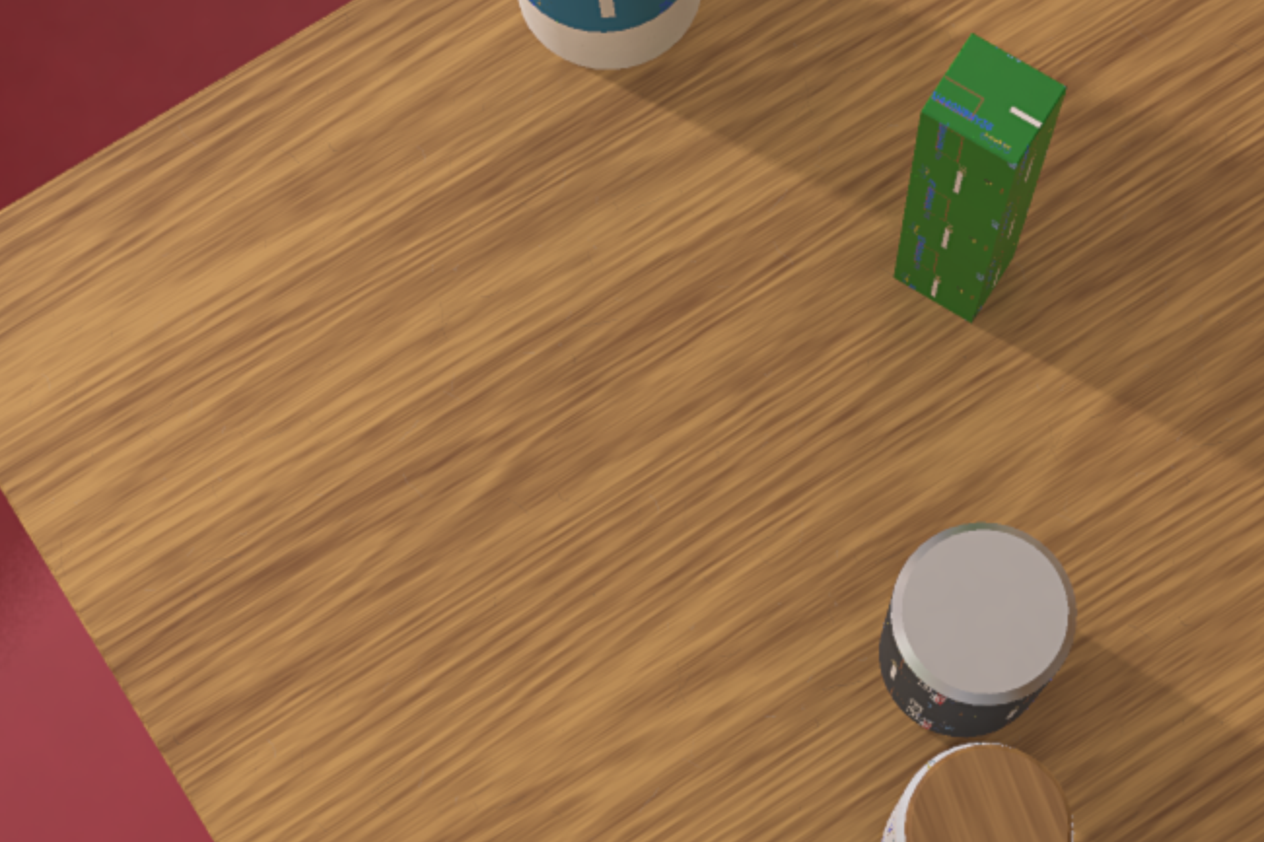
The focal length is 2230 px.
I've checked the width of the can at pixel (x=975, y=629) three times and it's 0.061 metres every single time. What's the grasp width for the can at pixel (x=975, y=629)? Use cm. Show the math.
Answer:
Real span ≈ 6.1 cm (your figure)
There's nothing to calculate: the width is 6.1 cm.
